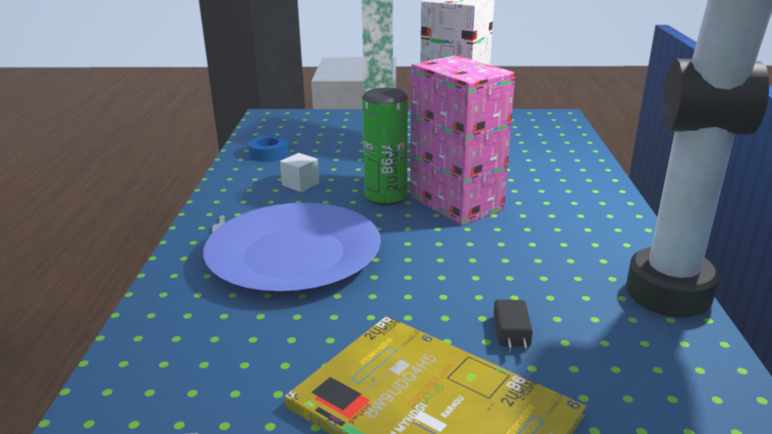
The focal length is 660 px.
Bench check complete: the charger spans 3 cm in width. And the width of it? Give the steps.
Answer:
Actual span = 3.0 cm (as stated)
Answer: 3.0 cm
